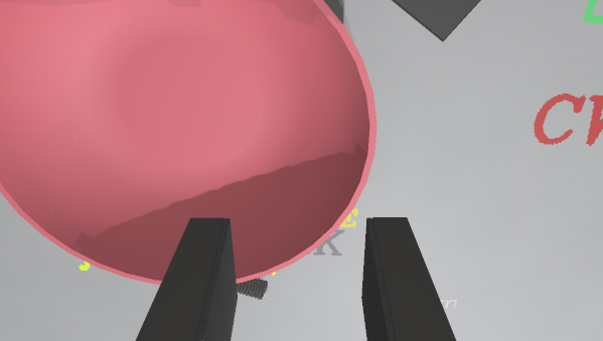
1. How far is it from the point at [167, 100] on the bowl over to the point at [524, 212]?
Around 8.1 inches
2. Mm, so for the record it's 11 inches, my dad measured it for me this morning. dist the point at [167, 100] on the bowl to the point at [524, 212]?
11 inches
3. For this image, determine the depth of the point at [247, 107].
Around 13 inches
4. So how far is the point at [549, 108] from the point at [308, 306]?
Around 9.8 inches
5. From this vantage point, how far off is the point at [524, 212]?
Around 15.3 inches
